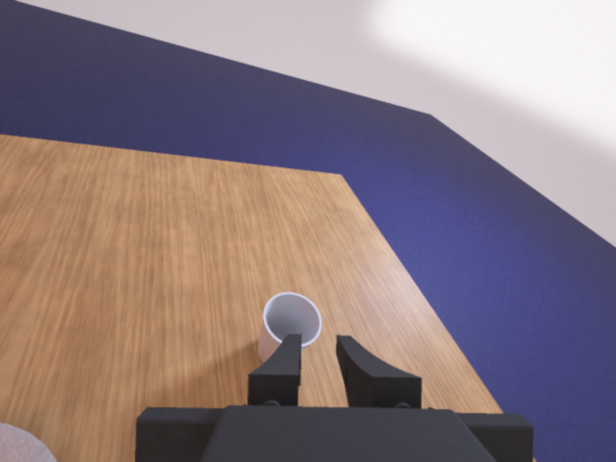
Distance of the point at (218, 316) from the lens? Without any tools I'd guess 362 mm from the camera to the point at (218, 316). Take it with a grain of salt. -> 418 mm
